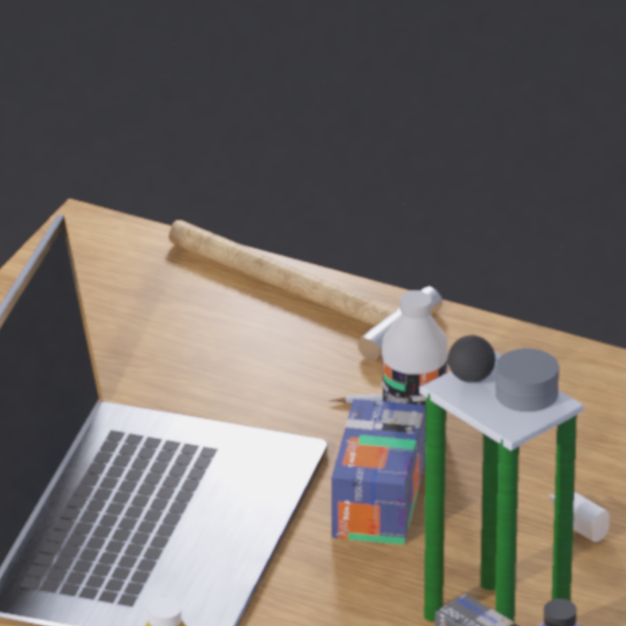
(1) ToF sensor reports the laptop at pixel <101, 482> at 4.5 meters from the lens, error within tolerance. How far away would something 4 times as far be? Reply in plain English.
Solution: That would be 18 meters.
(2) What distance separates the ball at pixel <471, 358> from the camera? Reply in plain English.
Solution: 4.2 meters.
